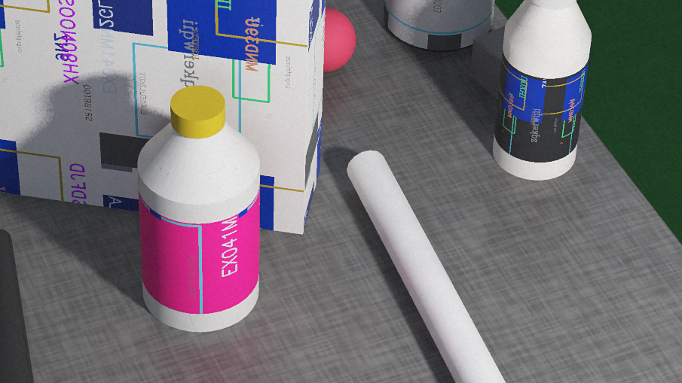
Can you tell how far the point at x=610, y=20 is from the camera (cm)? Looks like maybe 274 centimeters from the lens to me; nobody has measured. 307 centimeters
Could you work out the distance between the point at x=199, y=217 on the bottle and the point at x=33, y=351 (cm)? 13 centimeters
